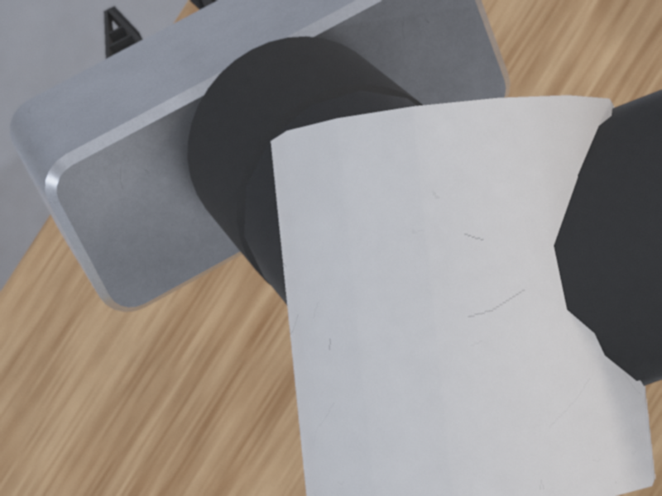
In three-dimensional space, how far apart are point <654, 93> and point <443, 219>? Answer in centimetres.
6.3
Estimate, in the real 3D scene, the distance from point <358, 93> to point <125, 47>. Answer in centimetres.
18.1
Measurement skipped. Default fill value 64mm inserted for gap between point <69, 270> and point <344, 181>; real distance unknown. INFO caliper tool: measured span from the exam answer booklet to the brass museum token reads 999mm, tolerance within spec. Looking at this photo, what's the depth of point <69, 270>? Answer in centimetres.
77.5
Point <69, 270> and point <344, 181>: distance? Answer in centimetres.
39.9
